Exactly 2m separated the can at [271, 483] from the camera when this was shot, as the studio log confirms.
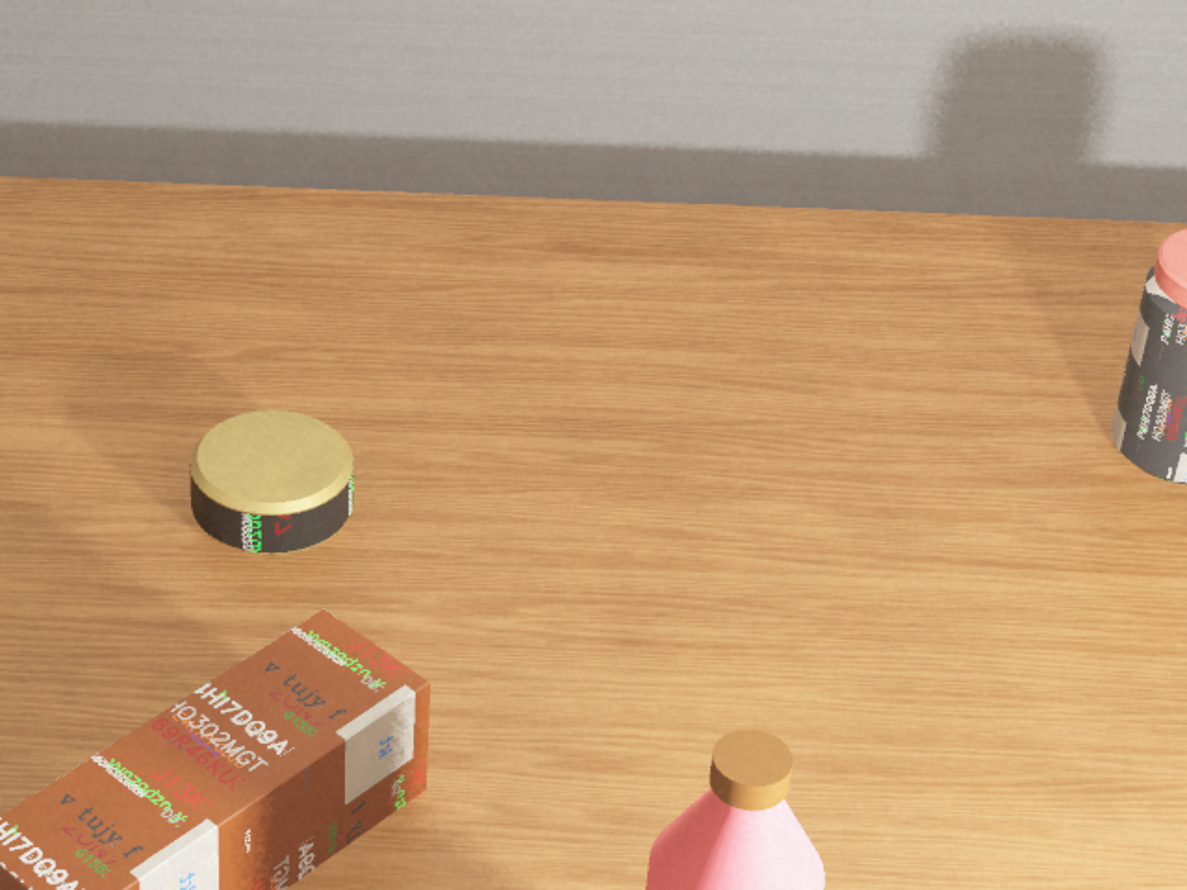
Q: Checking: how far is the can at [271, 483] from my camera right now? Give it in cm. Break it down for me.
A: Distance from the camera ≈ 200.0 cm (from the question)
No estimate is needed, so the answer is 200.0 cm.
